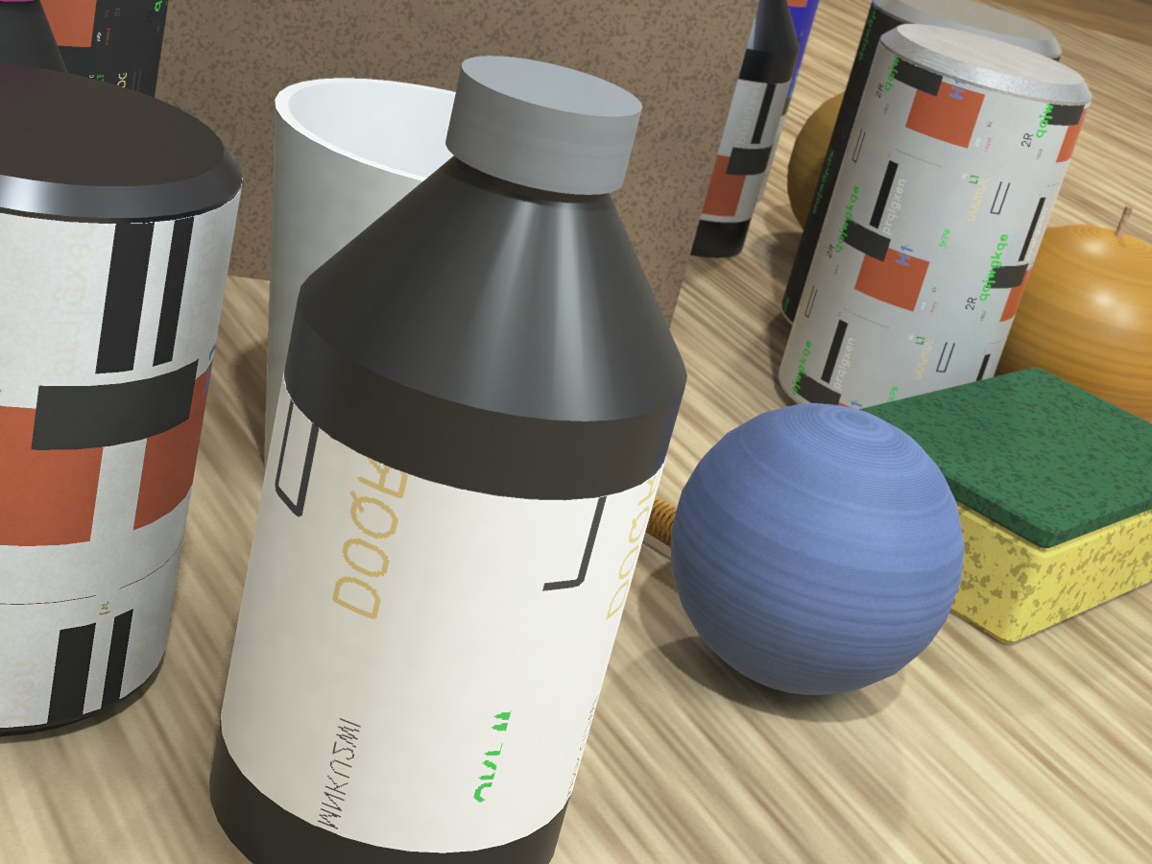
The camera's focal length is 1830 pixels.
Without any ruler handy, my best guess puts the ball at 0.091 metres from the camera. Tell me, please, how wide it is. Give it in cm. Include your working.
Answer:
Distance ≈ 40.8 cm
Opposite edges: (713, 445), (920, 652)
Apparent span = √((920 − 713)² + (652 − 445)²) = 293 px
Physical span = distance × apparent span / focal length = 40.8 × 293 / 1830 = 6.5 cm
